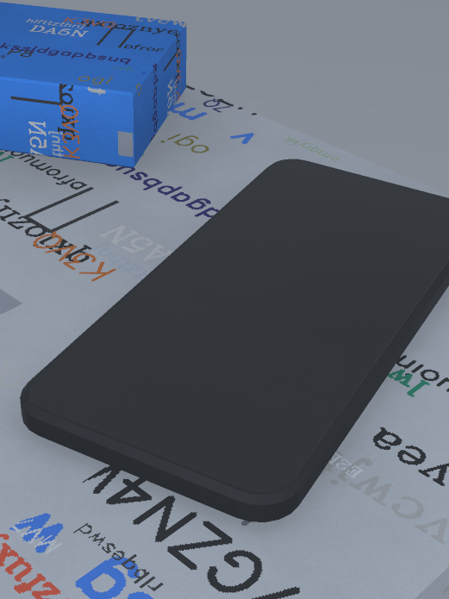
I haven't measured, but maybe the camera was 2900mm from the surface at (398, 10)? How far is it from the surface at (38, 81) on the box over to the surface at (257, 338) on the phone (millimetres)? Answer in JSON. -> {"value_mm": 133}
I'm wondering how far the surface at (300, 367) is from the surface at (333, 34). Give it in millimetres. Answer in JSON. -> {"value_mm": 2394}
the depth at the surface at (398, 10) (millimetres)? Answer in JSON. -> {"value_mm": 2706}
